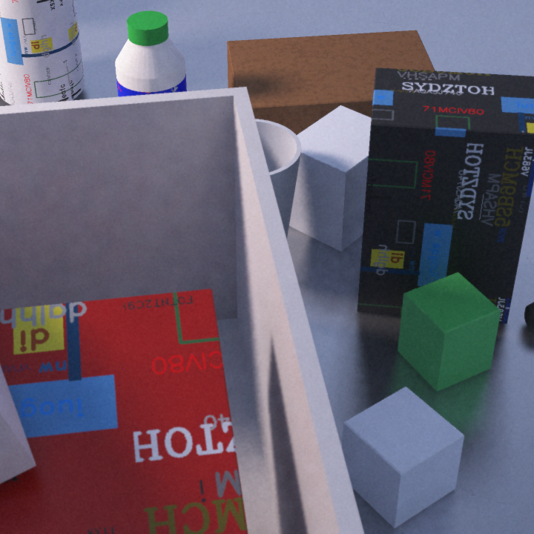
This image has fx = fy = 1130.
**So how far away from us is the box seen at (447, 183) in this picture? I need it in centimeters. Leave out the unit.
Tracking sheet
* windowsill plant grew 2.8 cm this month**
66.5

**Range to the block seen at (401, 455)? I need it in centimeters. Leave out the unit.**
58.5

